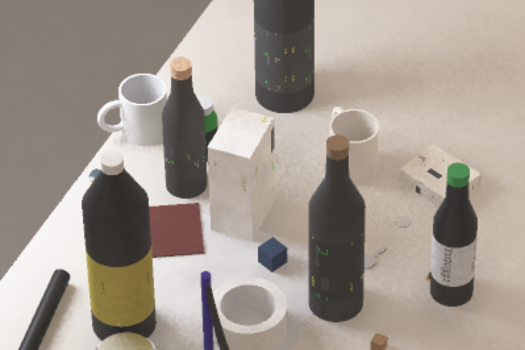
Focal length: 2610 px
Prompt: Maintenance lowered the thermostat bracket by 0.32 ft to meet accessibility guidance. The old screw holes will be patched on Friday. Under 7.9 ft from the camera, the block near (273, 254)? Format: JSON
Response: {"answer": false}

